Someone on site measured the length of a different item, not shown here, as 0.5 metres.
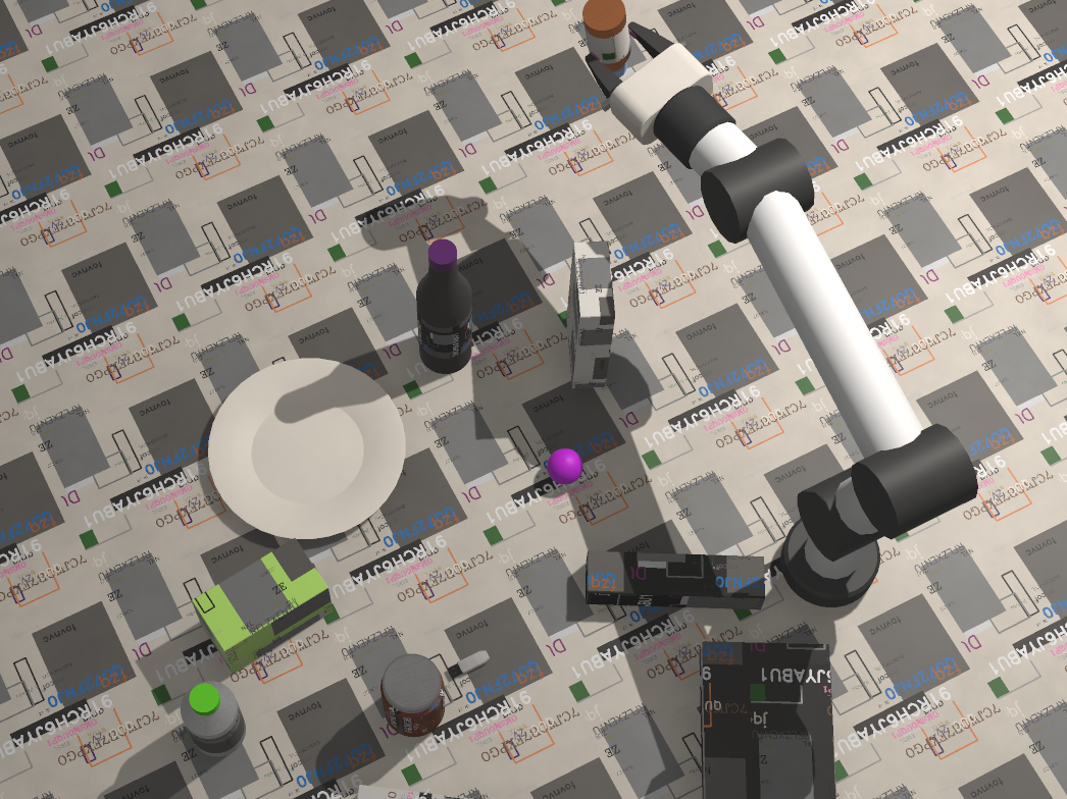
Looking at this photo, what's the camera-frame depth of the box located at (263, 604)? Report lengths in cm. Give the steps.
Actual span ≈ 13.0 cm
Edges: (210, 637), (317, 571)
Span in pixels = √((317 - 210)² + (637 - 571)²) = 126 px
Focal length ≈ 1970 px
Distance = focal length · actual span / span in pixels = 1970 · 13.0 / 126 = 203.3 cm
